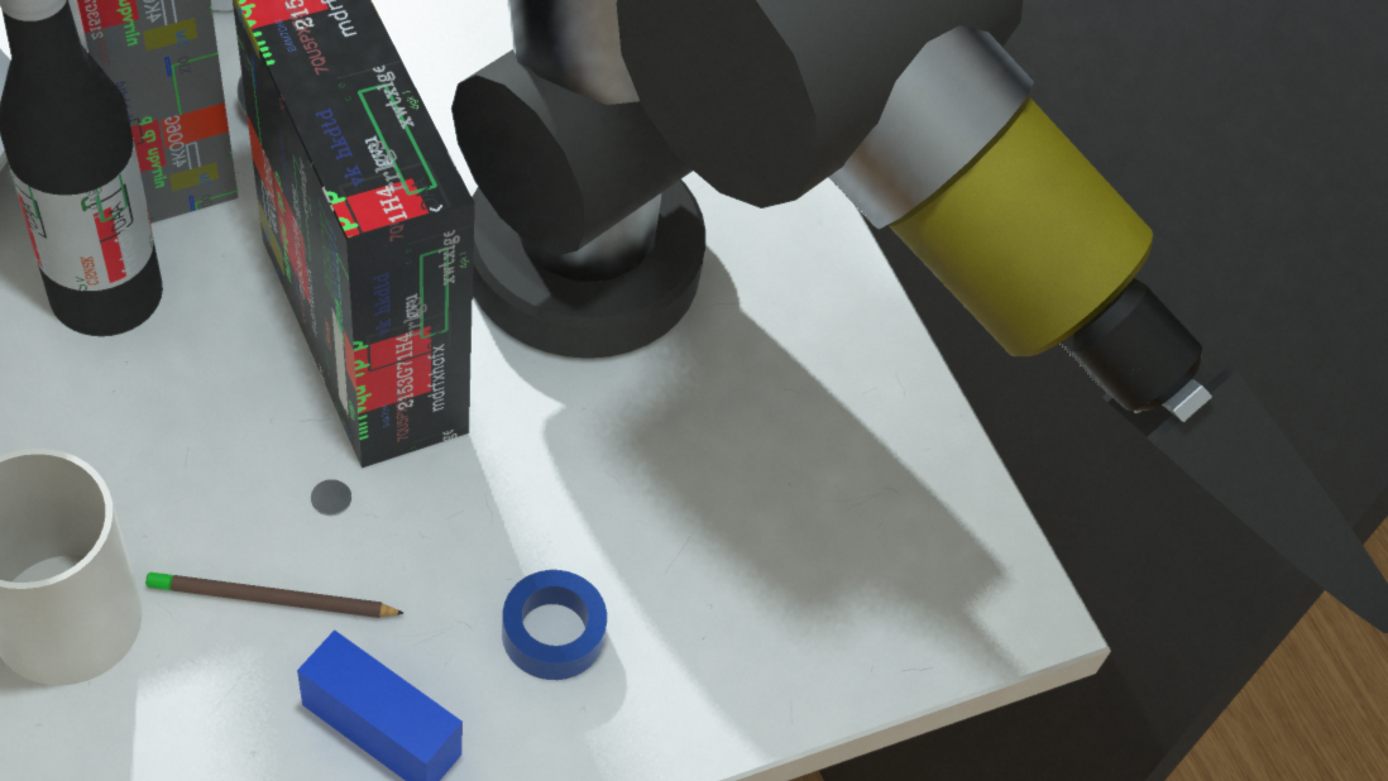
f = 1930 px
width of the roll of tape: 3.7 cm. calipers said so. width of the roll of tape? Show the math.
True size = 3.7 cm (as stated)
There's nothing to calculate: the width is 3.7 cm.
